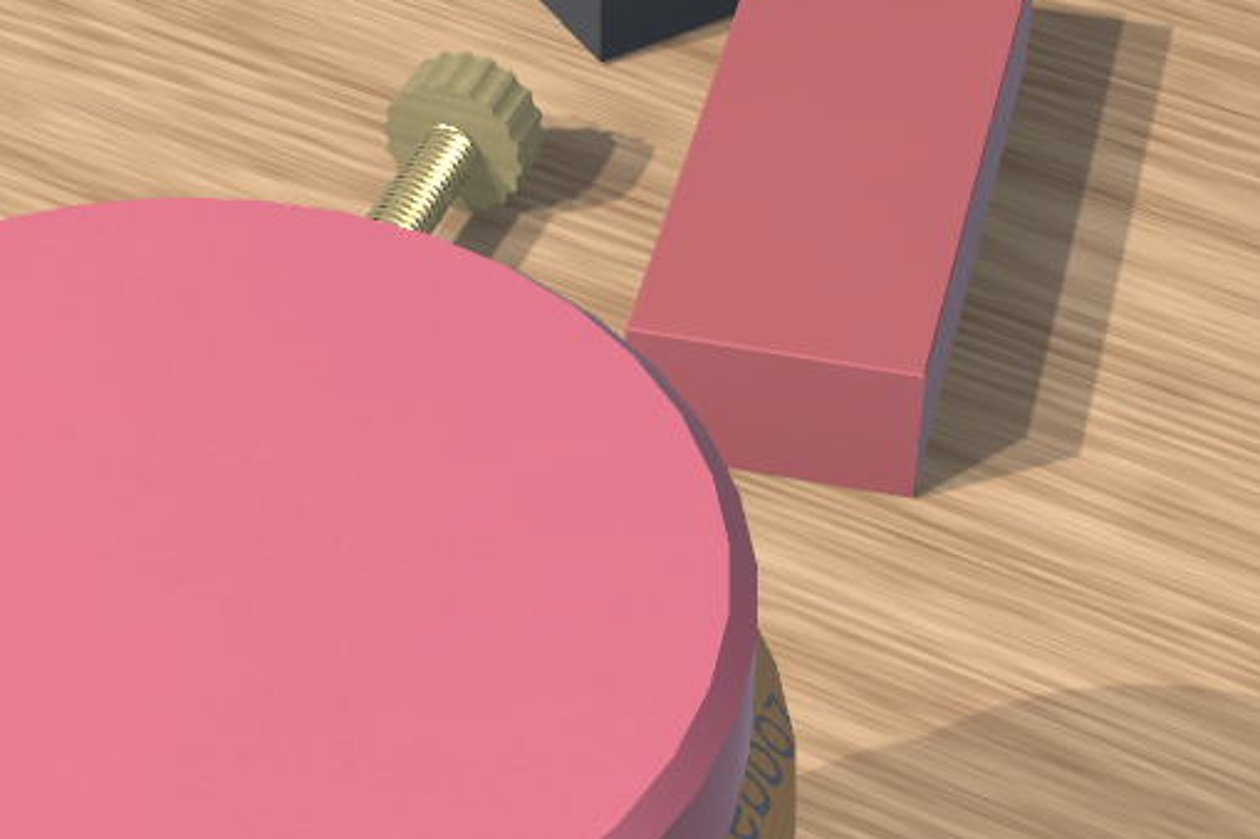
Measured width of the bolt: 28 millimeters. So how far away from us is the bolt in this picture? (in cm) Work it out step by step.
True size = 2.8 cm (as stated)
Edge pixels: (385, 131), (536, 159)
Size in pixels = √((536 - 385)² + (159 - 131)²) = 154 px
Focal length ≈ 3670 px
Distance from the camera = focal length × true size / size in pixels = 3670 × 2.8 / 154 = 66.7 cm
